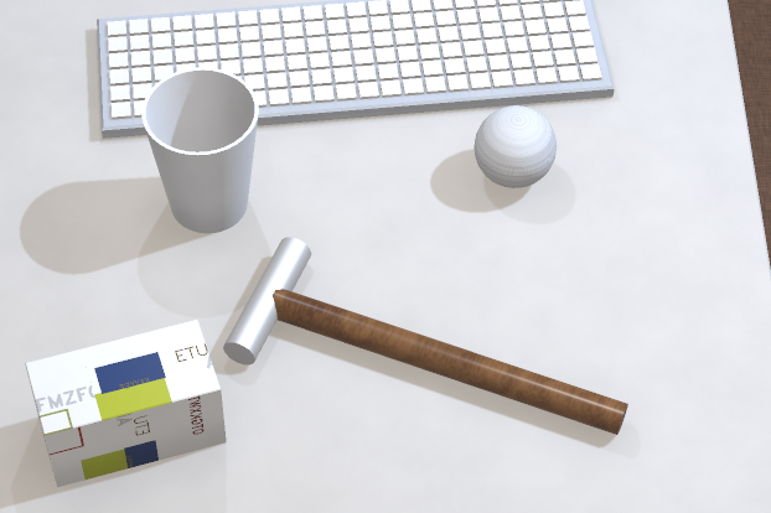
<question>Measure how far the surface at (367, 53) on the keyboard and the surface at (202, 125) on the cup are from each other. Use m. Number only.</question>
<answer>0.18</answer>
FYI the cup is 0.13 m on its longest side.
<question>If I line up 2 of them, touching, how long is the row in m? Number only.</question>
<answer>0.26</answer>
